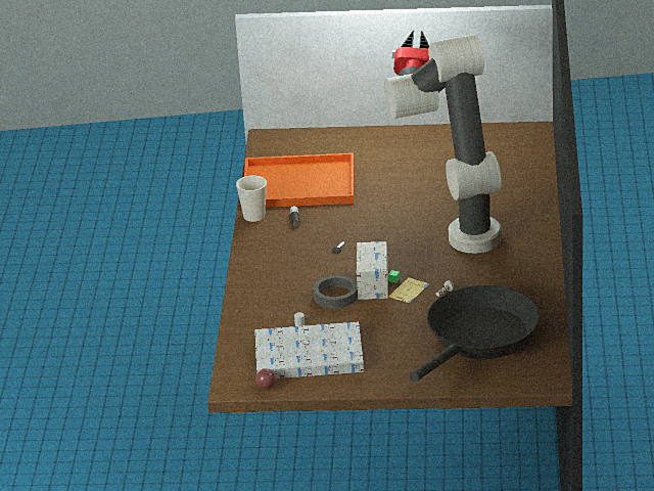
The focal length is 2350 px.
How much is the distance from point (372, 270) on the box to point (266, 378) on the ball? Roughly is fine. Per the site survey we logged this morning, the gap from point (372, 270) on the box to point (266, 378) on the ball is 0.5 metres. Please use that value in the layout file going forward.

0.5 metres

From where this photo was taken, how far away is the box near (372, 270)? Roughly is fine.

6.3 metres

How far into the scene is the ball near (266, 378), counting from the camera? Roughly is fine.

6 metres

